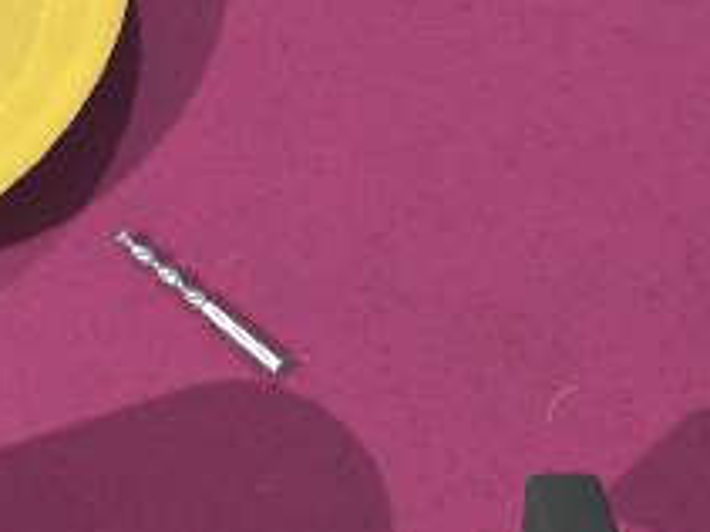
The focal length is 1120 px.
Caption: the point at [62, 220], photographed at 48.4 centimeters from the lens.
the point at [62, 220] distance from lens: 48.4 centimeters.
